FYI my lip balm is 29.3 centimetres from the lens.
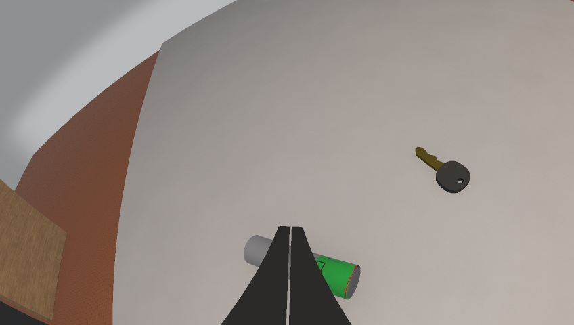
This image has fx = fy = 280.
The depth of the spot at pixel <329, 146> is 21.1 centimetres.
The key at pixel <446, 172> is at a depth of 15.4 centimetres.
